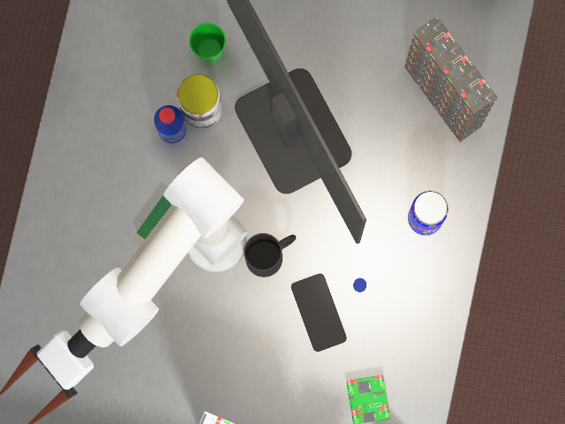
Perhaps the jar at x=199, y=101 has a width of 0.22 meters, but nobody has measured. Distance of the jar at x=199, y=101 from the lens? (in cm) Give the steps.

Physical size ~ 7.9 cm
Edges: (180, 107), (219, 94)
Apparent size = sqrt((219 - 180)**2 + (107 - 94)**2) = 41 px
Focal length ~ 1780 px
Depth = focal length * physical size / apparent size = 1780 * 7.9 / 41 = 343.0 cm
